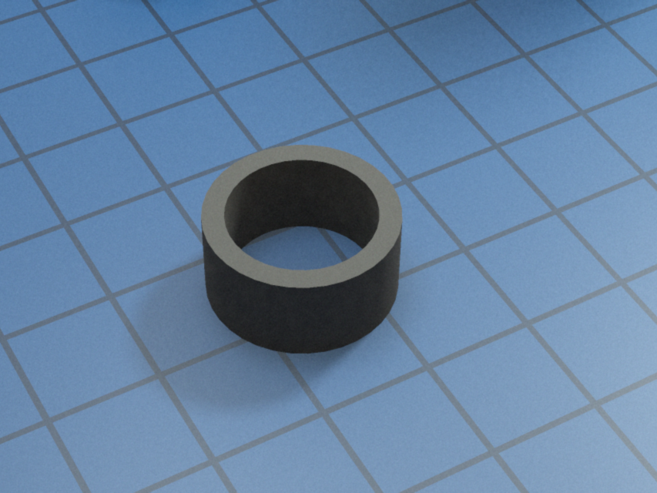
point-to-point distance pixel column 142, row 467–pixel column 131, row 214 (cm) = 16.5
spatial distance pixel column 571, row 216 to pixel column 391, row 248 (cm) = 13
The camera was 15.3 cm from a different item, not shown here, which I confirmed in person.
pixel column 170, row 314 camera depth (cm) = 81.4
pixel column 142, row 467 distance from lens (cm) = 74.9
